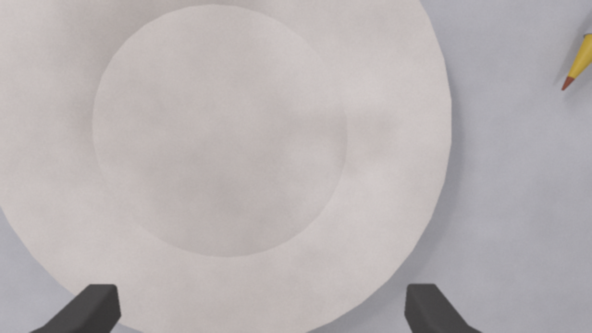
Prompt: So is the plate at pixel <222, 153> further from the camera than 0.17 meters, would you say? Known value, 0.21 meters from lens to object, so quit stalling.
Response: yes

